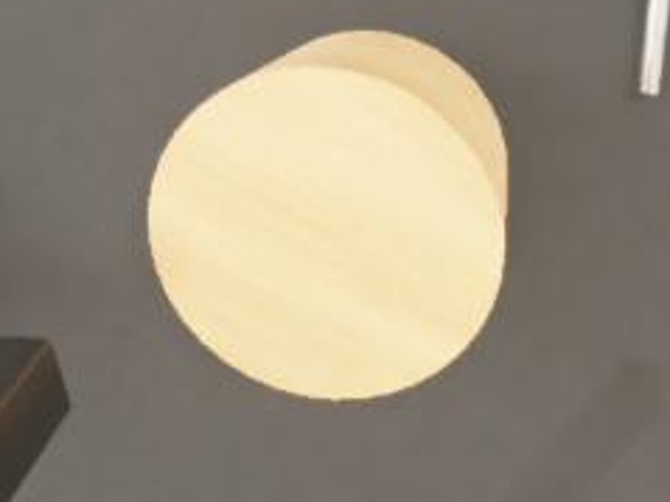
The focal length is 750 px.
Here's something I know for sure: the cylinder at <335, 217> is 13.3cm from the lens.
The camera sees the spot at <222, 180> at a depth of 13.5cm.
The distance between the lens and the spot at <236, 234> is 13.9cm.
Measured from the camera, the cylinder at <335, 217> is 13.3cm away.
